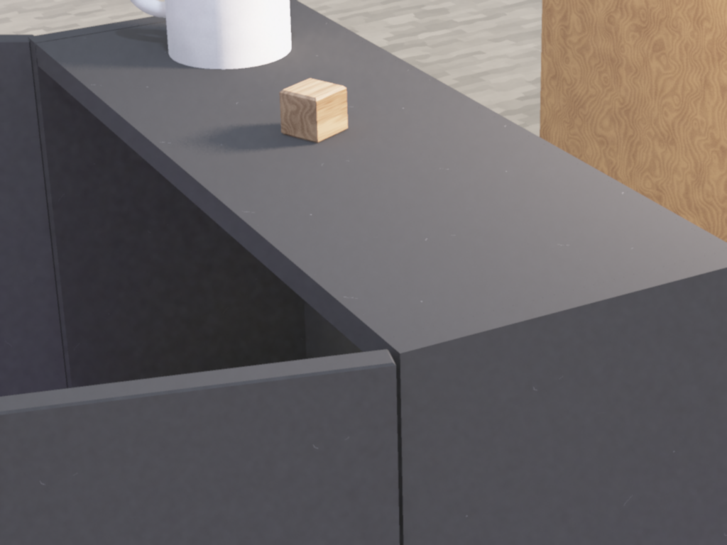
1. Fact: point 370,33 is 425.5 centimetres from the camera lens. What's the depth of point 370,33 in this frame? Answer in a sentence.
The camera is 425.5 centimetres from point 370,33.
